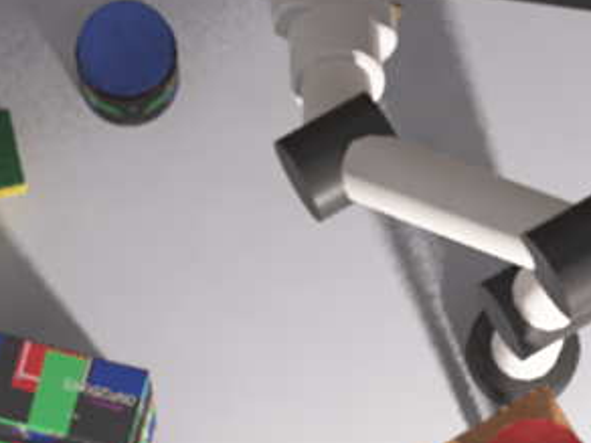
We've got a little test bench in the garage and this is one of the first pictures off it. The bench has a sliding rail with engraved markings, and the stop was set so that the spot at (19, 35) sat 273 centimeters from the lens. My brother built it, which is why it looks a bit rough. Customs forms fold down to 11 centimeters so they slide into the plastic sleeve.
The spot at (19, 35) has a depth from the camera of 273 centimeters.
